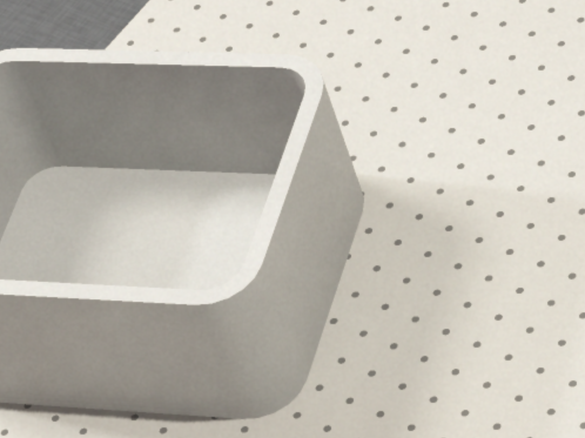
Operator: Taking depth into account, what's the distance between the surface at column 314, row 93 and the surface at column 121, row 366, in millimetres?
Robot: About 81mm, straight-line.
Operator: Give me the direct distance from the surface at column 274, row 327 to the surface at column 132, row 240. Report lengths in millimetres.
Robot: Roughly 74mm.
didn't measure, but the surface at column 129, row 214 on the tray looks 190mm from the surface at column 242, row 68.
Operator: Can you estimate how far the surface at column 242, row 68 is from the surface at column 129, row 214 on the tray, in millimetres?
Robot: About 56mm.
